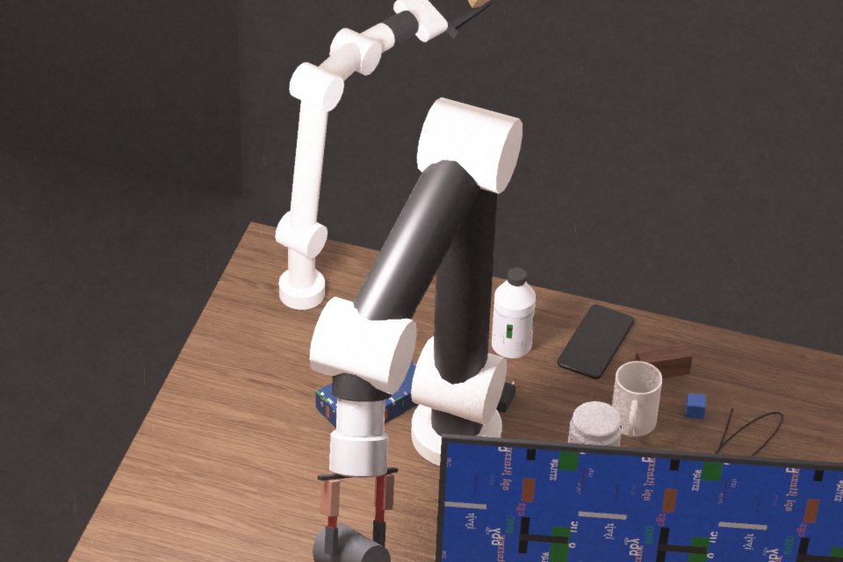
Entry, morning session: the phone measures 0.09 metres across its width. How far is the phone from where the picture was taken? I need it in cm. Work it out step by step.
Physical span ≈ 9.0 cm, as given
Opposite edges: (576, 330), (615, 353)
Span in the image = √((615 - 576)² + (353 - 330)²) = 45 px
Focal length ≈ 2390 px
Depth = focal length × physical span / span in the image = 2390 × 9.0 / 45 = 478.0 cm
